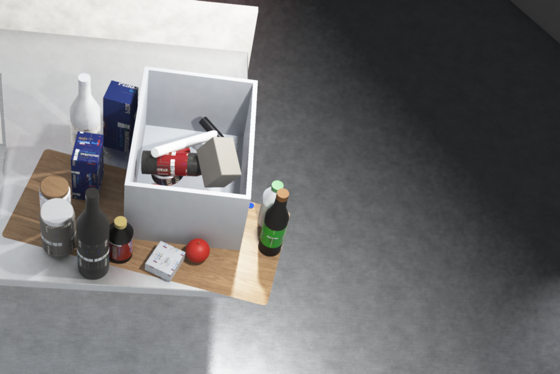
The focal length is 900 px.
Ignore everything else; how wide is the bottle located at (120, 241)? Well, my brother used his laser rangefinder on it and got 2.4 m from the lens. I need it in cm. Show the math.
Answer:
Depth ≈ 240.0 cm (as stated)
Edge pixels: (109, 239), (132, 239)
Apparent size = 132 - 109 = 23 px
True size = depth · apparent size / focal length = 240.0 · 23 / 900 = 6.1 cm
